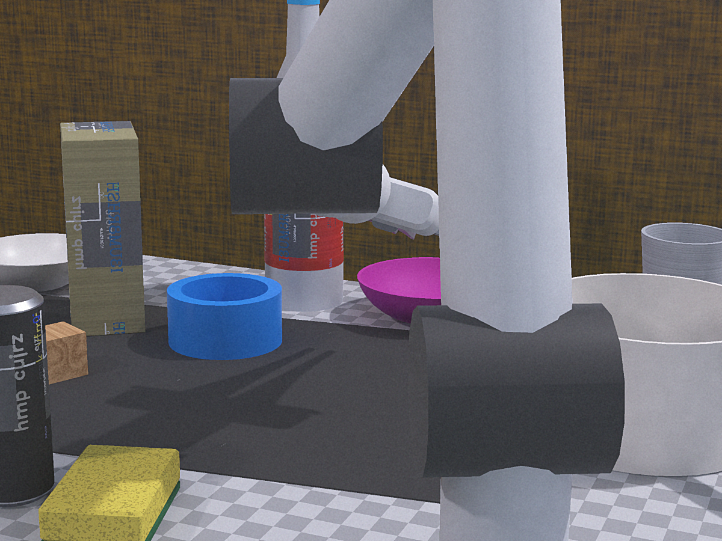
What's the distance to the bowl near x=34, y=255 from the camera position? The bowl near x=34, y=255 is at a depth of 1338 millimetres.
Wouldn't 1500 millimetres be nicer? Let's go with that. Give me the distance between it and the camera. The depth of the bowl near x=34, y=255 is 1338 millimetres.
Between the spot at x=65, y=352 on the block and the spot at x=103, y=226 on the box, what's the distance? The direct distance between the spot at x=65, y=352 on the block and the spot at x=103, y=226 on the box works out to 136 millimetres.
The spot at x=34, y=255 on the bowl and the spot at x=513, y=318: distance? As the crow flies, the spot at x=34, y=255 on the bowl to the spot at x=513, y=318 is 837 millimetres.
